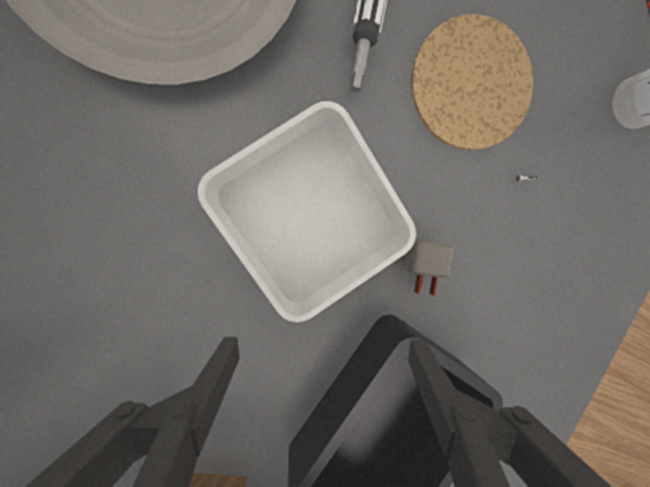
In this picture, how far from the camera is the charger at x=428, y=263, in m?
0.201
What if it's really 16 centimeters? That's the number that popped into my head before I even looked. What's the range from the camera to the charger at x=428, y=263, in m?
0.201
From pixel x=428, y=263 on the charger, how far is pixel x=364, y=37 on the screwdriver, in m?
0.168
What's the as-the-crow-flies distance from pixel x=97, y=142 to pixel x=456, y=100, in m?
0.269
